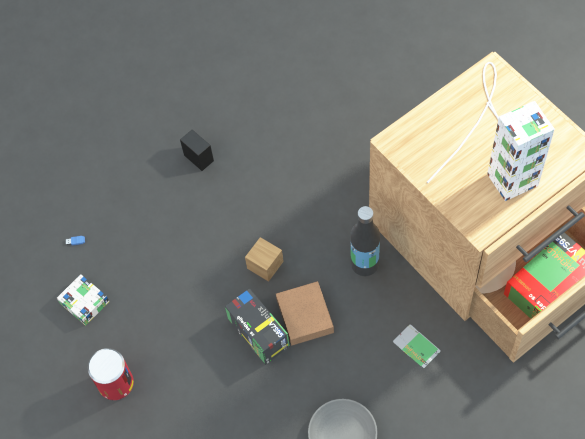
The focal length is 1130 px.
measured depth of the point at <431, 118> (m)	2.2
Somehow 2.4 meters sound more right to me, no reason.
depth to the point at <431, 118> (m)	2.2
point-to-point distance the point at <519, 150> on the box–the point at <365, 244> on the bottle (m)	0.4
